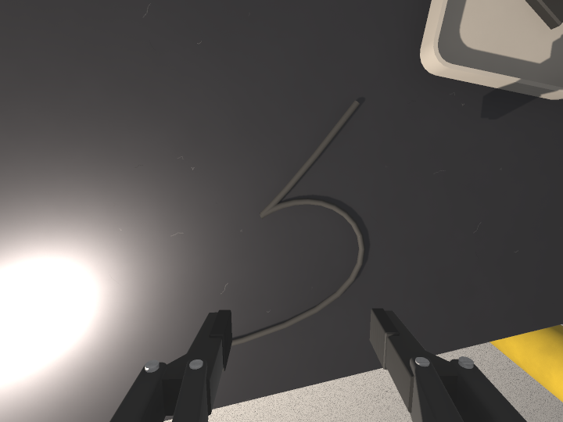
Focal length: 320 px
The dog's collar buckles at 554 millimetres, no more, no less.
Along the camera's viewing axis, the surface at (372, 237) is 309 millimetres out.
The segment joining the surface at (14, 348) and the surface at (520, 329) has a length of 500 millimetres.
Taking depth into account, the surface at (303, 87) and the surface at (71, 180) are 220 millimetres apart.
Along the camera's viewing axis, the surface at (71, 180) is 287 millimetres out.
